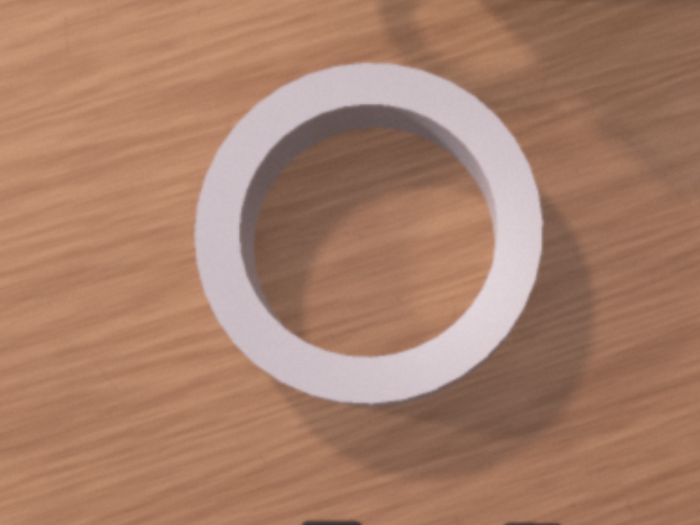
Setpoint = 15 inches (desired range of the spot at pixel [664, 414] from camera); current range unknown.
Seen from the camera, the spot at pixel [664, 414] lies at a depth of 12.7 inches.
